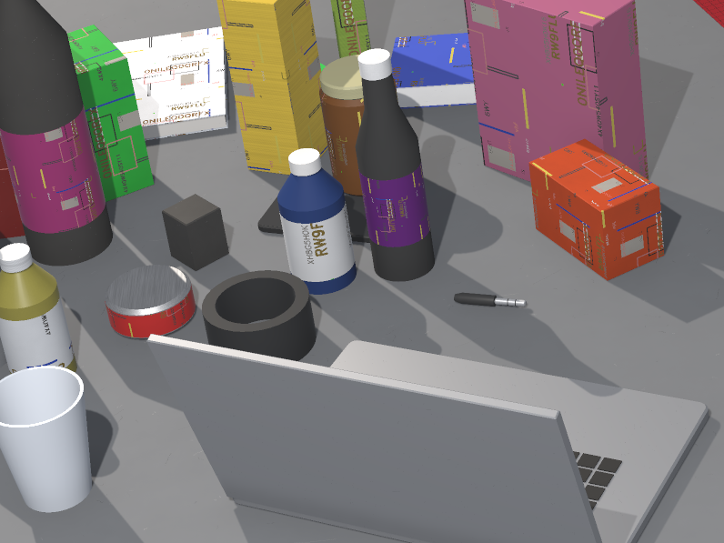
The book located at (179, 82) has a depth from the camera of 258 cm.
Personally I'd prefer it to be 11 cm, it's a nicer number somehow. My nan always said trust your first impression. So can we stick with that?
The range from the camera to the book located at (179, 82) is 258 cm.
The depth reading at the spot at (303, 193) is 216 cm.
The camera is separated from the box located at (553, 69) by 222 cm.
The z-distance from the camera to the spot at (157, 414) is 208 cm.
